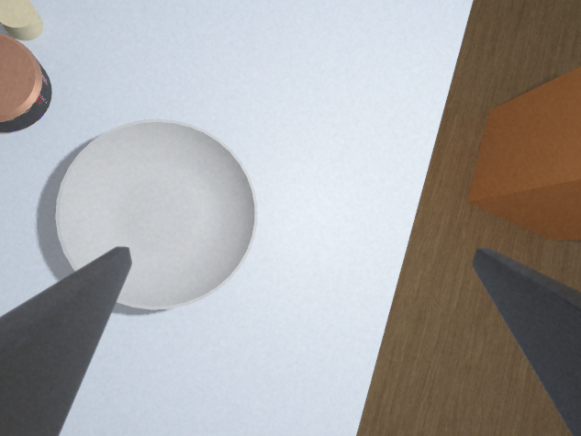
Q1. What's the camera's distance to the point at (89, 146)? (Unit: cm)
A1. About 32.8 cm

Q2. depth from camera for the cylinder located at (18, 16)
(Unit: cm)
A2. About 33.5 cm

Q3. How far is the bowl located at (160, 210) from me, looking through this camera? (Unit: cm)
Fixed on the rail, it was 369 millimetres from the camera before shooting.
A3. 36.9 cm

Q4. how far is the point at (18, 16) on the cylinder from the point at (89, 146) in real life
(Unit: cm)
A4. About 14.3 cm

